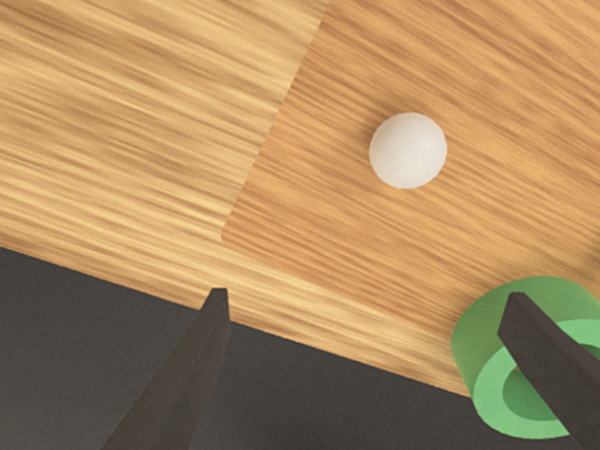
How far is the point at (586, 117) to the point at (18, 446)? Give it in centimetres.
209.2 centimetres
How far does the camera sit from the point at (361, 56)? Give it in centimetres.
22.6 centimetres
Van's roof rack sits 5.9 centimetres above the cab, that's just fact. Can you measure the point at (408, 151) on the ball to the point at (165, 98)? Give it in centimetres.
14.4 centimetres
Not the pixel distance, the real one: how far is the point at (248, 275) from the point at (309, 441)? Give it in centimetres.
151 centimetres
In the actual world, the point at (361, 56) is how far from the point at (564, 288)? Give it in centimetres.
21.3 centimetres
